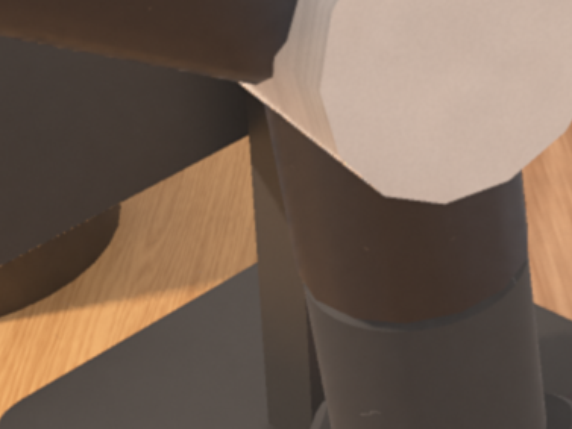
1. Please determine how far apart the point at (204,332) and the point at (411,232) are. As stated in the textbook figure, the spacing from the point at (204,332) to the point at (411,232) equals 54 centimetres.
54 centimetres.
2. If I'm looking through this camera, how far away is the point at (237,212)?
115.3 centimetres.
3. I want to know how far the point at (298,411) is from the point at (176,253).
21.3 centimetres.
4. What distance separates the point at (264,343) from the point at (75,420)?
11.1 centimetres.
